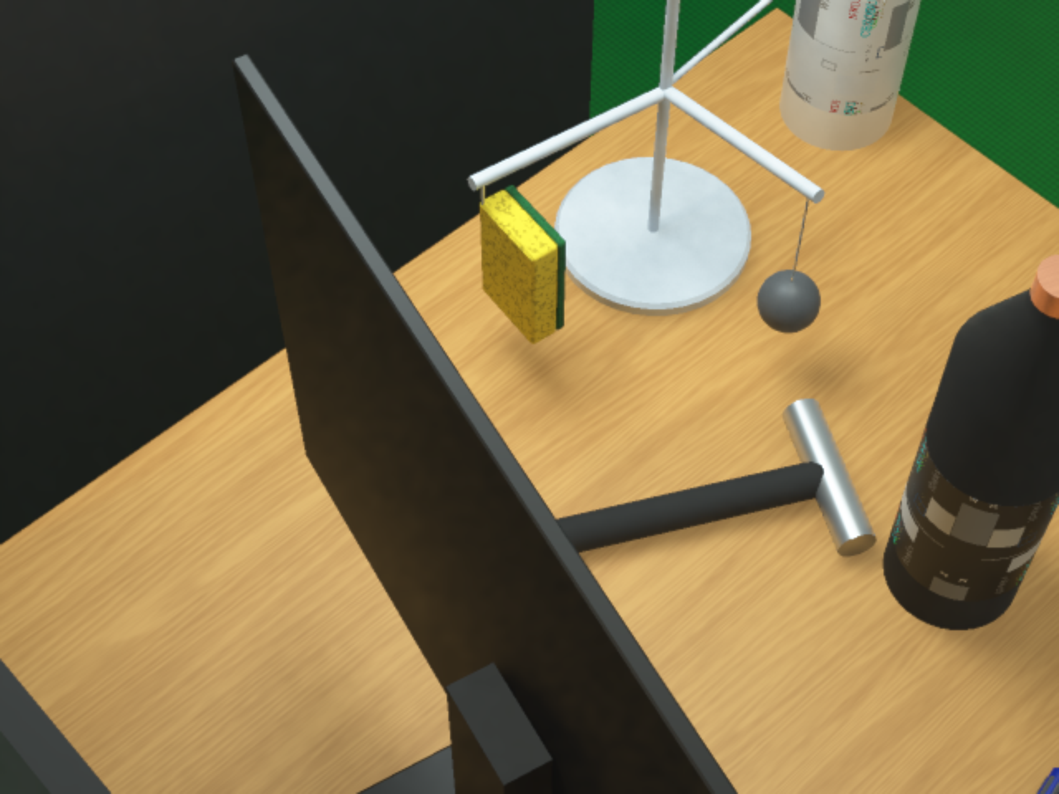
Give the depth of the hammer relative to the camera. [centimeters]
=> 119.4cm
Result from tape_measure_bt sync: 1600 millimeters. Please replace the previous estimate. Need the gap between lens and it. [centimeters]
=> 160cm
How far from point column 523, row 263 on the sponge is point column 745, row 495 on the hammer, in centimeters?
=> 28.3cm
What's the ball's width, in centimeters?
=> 5.4cm
